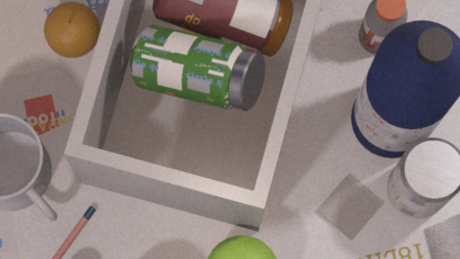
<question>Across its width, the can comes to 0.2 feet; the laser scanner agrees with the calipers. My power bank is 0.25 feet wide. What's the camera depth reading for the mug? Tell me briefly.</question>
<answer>Depth: 4.9 feet.</answer>
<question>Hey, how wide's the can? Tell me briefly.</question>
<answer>0.2 feet</answer>
